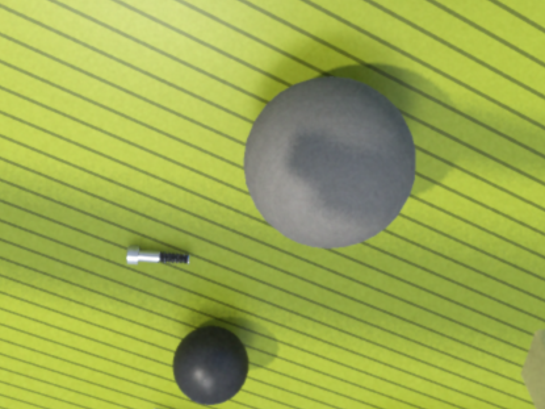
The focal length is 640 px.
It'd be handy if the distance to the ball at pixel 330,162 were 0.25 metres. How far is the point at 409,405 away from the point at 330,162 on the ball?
About 0.227 metres

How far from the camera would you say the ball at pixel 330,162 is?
About 0.22 metres

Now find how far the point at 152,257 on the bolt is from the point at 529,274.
About 0.192 metres

